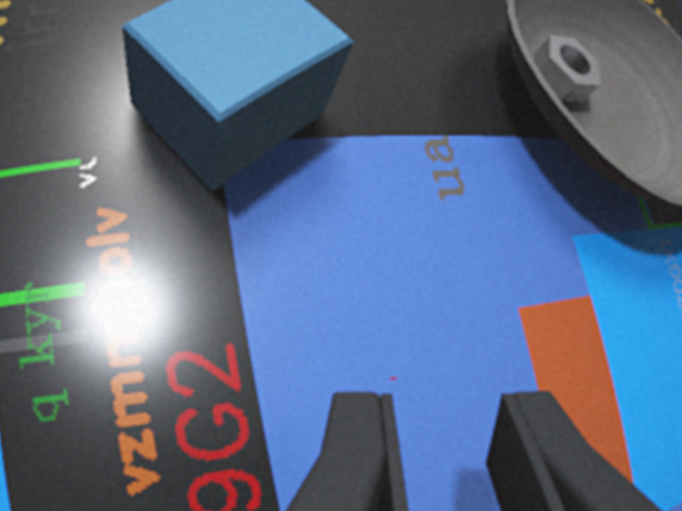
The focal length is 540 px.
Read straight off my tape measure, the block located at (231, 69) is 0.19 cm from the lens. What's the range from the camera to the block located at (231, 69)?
0.19 cm can't be right. It looks like about 13 cm.
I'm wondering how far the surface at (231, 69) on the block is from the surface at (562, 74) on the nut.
13.8 cm
